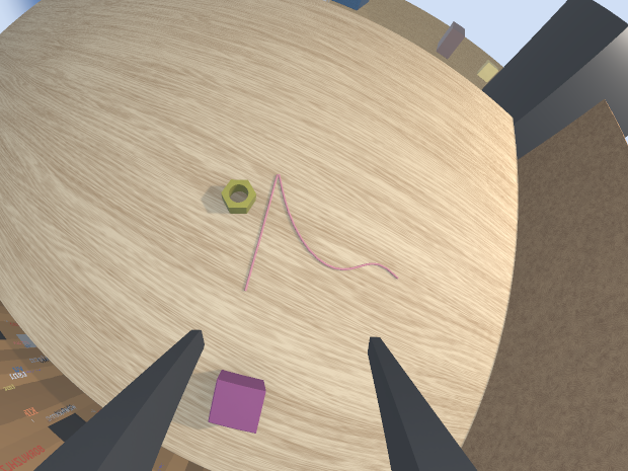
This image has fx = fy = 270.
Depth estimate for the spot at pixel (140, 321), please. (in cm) 26.4
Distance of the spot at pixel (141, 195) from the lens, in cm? 30.6
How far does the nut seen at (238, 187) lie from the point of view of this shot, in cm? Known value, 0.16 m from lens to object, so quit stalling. 16
